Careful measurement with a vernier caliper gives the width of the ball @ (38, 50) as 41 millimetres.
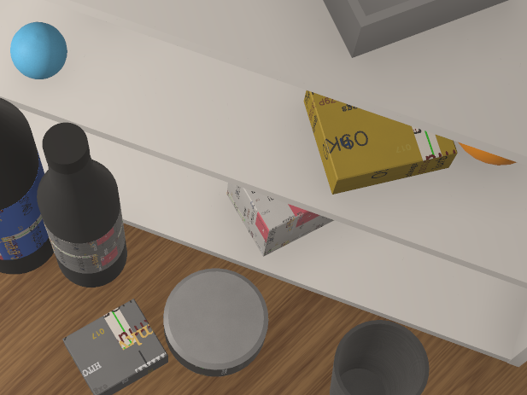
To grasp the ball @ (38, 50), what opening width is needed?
41 millimetres wide.

